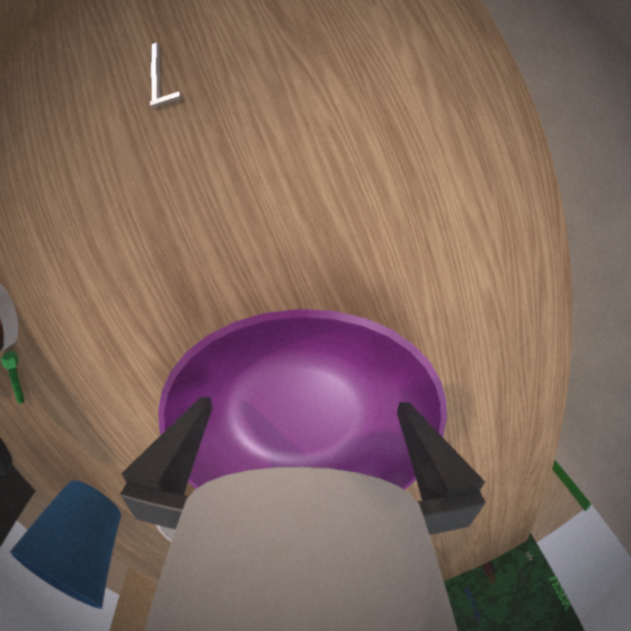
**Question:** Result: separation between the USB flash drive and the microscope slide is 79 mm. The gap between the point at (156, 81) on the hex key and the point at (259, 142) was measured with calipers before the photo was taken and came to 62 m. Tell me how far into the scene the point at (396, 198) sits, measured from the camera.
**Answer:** I'd say 123 mm.

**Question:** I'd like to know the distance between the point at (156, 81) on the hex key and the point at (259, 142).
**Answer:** 62 m can't be right. It looks like about 62 mm.

